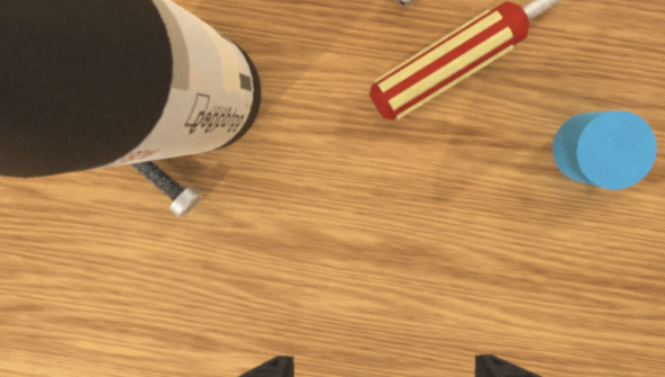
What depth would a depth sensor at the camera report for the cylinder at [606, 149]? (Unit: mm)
168mm
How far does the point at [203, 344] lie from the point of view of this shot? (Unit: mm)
217mm
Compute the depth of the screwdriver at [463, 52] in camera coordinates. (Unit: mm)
171mm
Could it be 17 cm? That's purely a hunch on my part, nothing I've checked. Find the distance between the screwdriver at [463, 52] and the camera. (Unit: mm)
171mm
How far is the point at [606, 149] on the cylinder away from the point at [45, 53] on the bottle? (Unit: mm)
183mm
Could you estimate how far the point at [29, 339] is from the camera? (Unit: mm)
223mm
